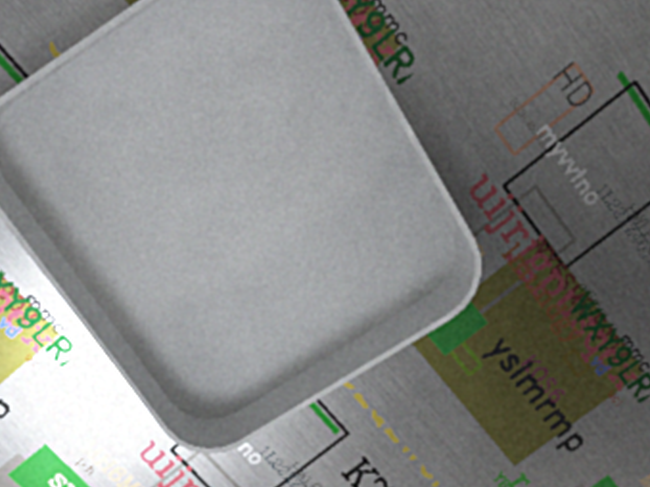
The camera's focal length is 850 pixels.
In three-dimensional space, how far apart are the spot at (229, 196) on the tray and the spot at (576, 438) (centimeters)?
18.4

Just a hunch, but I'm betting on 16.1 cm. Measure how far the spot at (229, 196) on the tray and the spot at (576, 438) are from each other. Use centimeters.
18.4

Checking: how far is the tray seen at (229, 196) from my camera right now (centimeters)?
32.4

